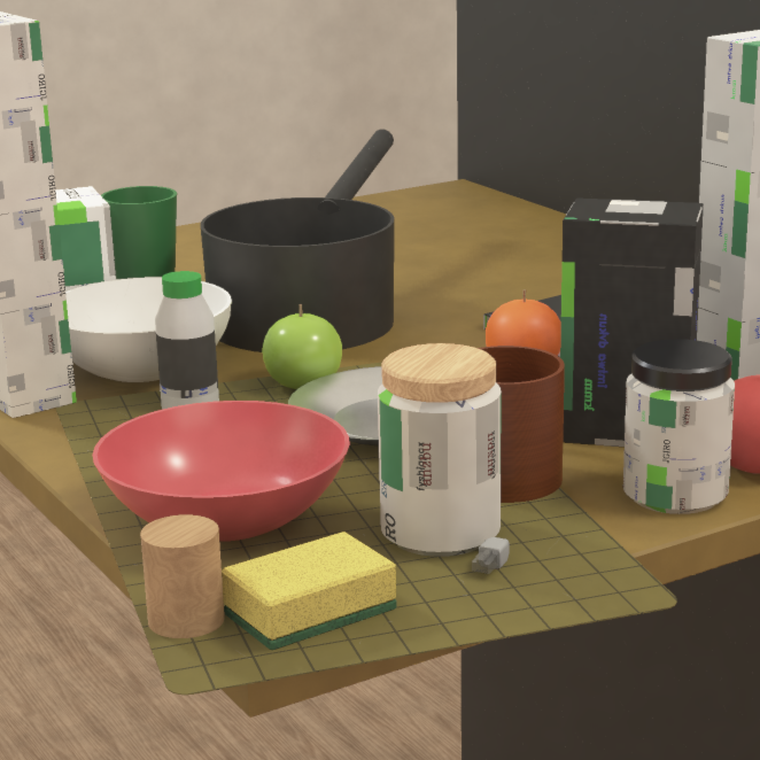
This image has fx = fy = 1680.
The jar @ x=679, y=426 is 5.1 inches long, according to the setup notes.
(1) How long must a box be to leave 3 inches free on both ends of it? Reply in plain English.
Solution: Going by the figure you gave, it's 11.1 inches.
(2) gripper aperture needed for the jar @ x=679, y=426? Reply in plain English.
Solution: 3 inches wide.
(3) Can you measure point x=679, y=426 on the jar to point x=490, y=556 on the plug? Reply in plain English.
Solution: Straight line: 6.9 inches.
